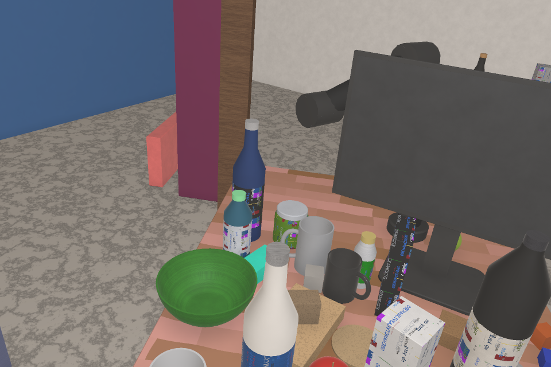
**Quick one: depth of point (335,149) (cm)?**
About 329.4 centimetres

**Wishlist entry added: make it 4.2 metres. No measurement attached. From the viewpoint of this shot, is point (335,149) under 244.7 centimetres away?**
Nope

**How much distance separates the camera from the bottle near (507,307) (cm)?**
About 62.6 centimetres

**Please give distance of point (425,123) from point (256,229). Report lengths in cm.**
About 45.9 centimetres

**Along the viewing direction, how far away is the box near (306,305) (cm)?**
About 77.8 centimetres

